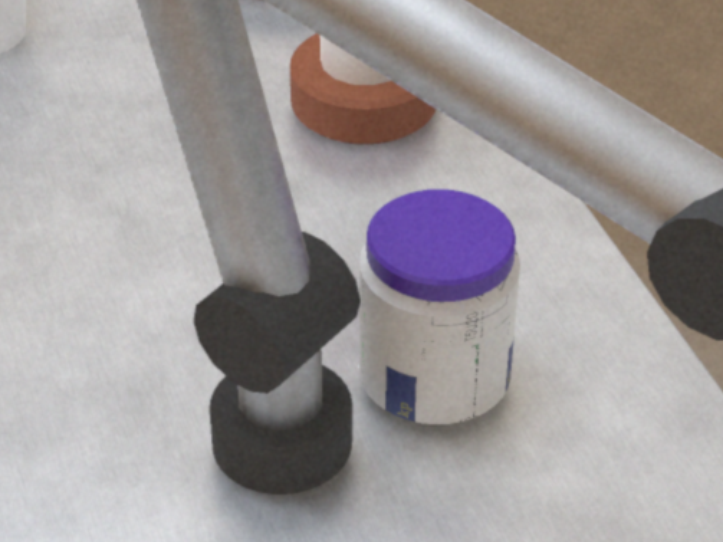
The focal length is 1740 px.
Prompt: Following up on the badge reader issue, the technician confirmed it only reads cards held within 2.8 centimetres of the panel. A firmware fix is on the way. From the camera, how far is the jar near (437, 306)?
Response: roughly 87.3 centimetres

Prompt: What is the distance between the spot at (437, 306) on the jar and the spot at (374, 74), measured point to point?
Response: roughly 27.3 centimetres

